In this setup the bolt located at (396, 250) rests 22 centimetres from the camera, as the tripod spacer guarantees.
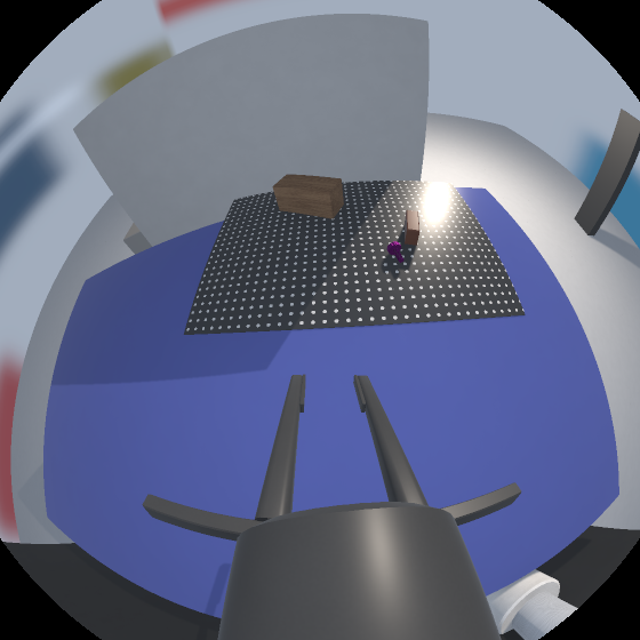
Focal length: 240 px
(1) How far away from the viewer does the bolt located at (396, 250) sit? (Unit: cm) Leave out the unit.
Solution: 22
